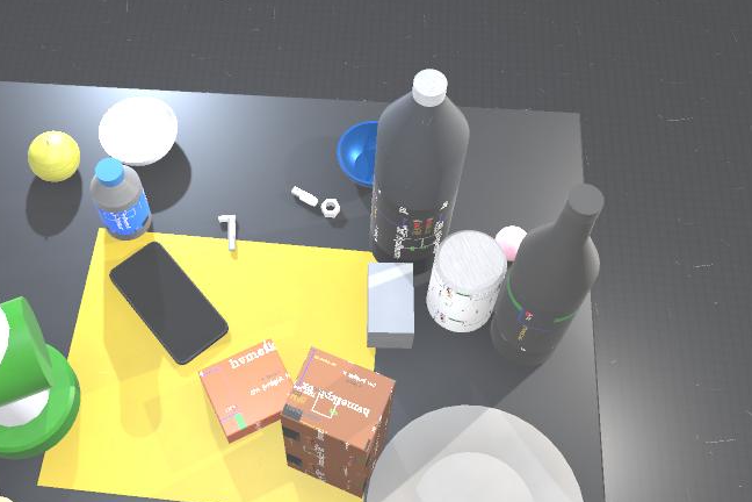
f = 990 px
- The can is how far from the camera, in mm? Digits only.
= 1000
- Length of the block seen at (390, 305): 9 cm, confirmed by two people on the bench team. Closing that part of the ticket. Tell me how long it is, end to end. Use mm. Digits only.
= 90
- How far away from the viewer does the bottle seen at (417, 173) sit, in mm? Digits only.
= 913
